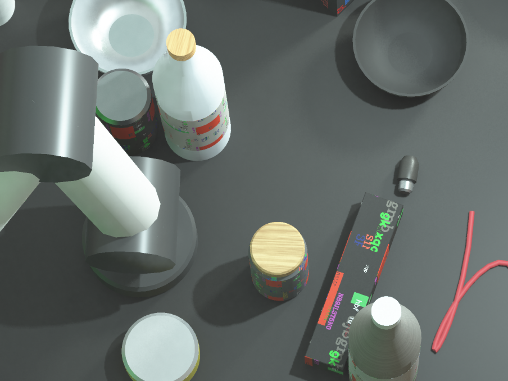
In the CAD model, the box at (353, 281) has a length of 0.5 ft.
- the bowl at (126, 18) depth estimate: 7.2 ft
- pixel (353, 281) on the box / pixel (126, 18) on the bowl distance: 1 ft
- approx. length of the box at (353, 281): 0.5 ft
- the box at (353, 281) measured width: 0.1 ft
